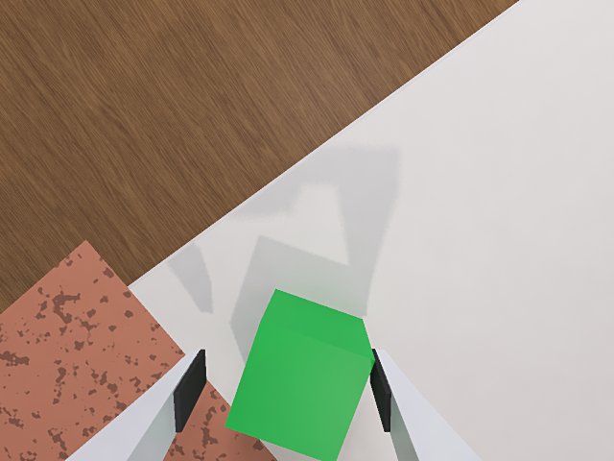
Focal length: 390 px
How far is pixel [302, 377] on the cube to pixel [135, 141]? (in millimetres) Around 1061 mm.
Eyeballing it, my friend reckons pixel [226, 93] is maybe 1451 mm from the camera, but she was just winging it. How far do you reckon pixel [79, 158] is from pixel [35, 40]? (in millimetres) Around 328 mm.
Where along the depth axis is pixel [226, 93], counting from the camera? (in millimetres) Around 1031 mm.
